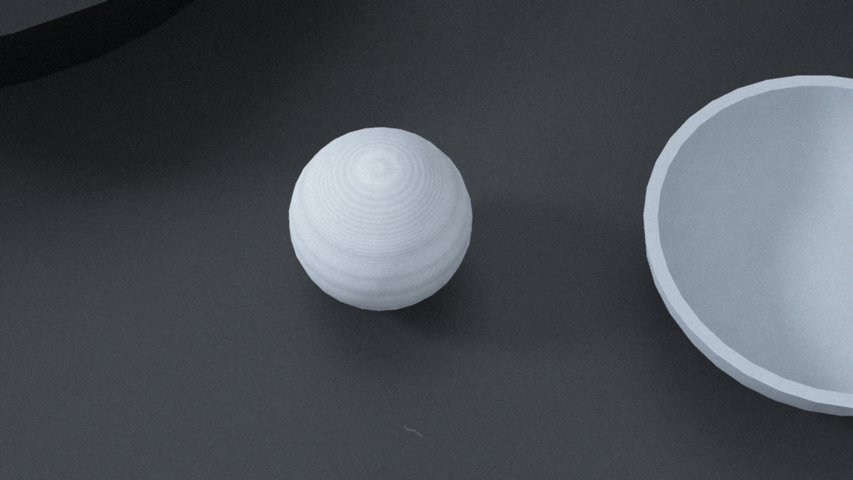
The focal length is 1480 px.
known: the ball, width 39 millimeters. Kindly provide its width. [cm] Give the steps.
Physical span = 3.9 cm (given)
Answer: 3.9 cm
